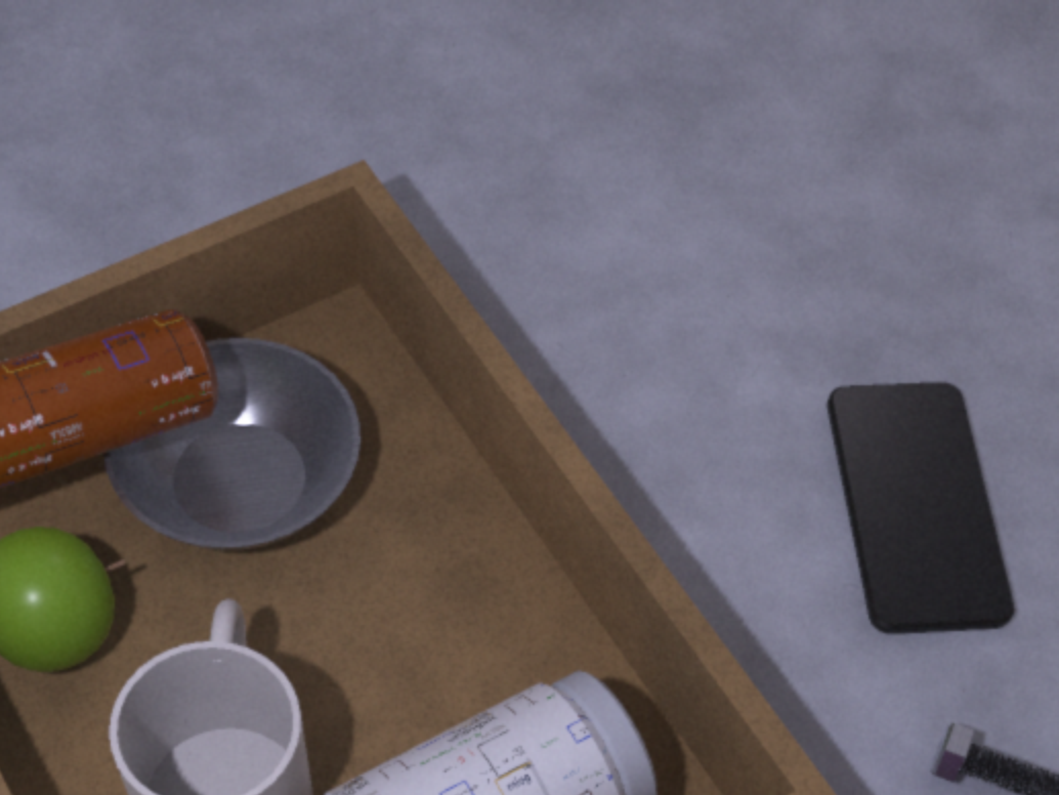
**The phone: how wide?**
about 2.7 inches

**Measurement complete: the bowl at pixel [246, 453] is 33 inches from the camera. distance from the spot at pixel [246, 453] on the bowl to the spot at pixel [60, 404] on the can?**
about 4.4 inches

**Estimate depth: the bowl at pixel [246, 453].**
33 inches

